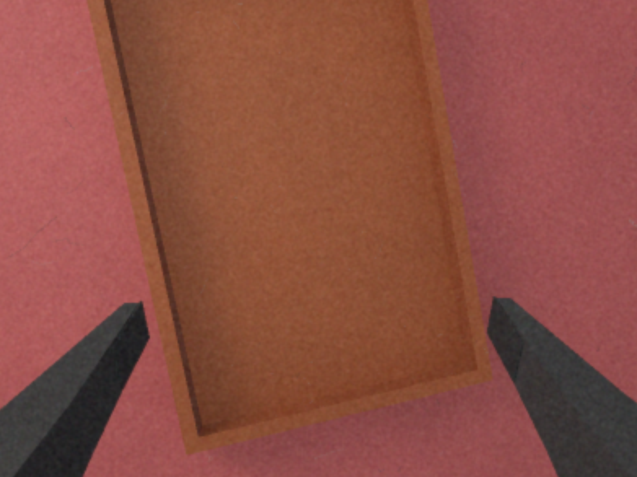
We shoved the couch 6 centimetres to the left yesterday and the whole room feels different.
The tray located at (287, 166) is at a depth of 24 centimetres.
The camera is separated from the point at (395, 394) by 24 centimetres.
